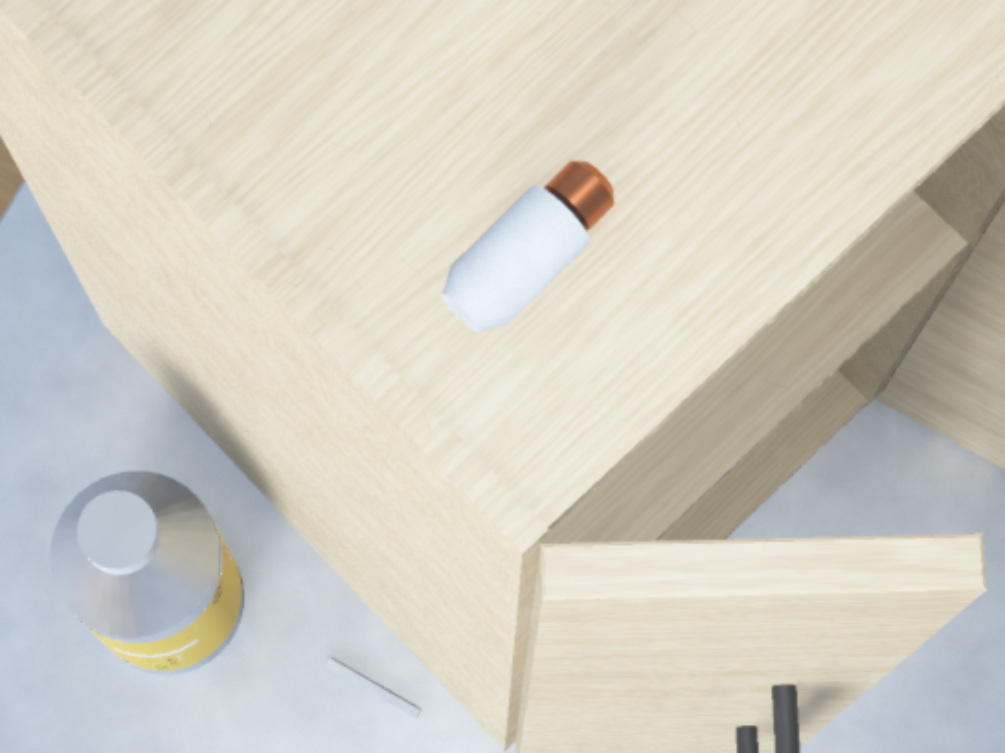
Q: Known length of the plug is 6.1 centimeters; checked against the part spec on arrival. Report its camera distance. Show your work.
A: Real size = 6.1 cm (from the question)
Edge pixels: (458, 314), (602, 175)
Size in pixels = √((602 − 458)² + (314 − 175)²) = 200 px
Focal length ≈ 2570 px
Distance from the camera = focal length × real size / size in pixels = 2570 × 6.1 / 200 = 78.4 cm
